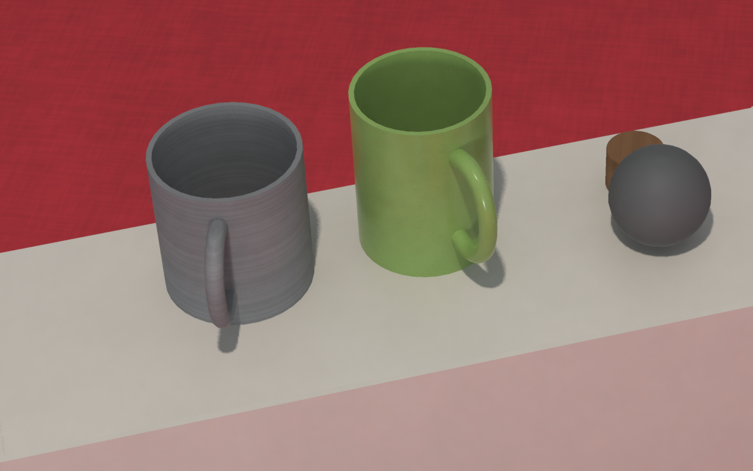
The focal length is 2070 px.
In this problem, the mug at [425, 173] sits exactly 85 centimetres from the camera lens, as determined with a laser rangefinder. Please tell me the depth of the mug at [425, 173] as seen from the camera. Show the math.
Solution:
Depth ≈ 85.0 cm (from the question)
No estimate is needed, so the answer is 85.0 cm.
